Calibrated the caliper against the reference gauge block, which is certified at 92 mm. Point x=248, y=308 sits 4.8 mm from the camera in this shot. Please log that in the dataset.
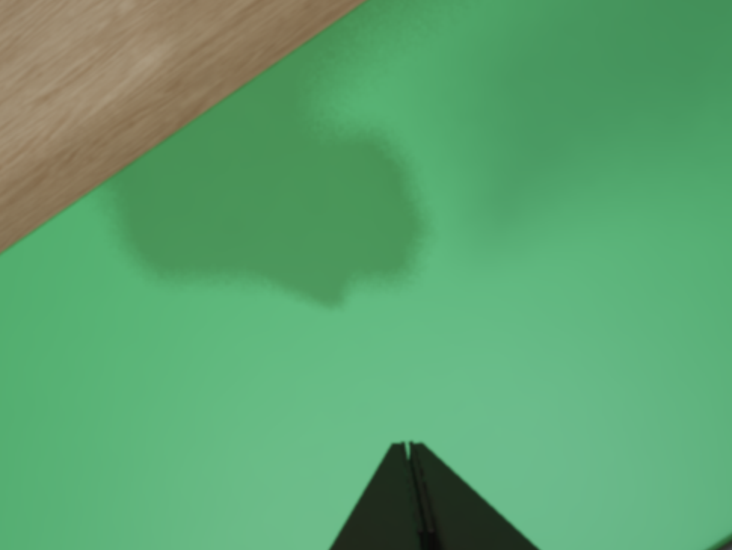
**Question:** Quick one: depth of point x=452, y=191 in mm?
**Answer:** 187 mm.

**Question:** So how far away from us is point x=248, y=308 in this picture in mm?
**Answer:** Roughly 194 mm. The 4.8 mm figure must have the wrong number or unit.

